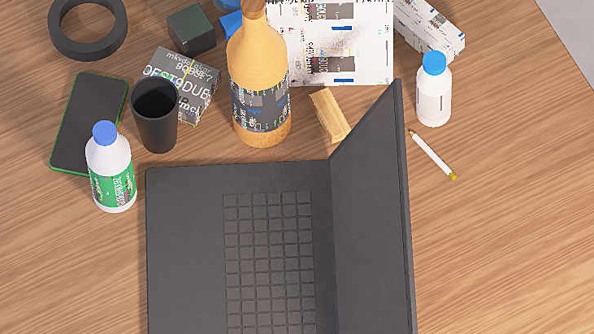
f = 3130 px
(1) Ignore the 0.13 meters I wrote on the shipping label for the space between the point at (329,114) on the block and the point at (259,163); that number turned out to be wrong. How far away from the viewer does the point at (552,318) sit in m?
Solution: 3.94 meters
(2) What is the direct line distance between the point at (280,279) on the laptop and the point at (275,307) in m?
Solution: 0.04 meters
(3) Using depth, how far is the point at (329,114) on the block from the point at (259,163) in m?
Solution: 0.11 meters
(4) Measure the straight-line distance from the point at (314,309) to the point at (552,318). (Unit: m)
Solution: 0.3 meters
